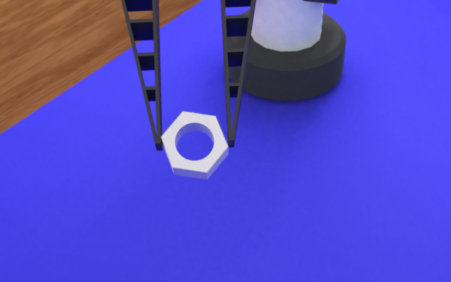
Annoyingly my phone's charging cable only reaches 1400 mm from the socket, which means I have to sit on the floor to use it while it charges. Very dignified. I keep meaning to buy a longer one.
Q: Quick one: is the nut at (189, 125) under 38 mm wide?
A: Yes
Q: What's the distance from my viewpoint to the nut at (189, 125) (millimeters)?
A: About 411 mm
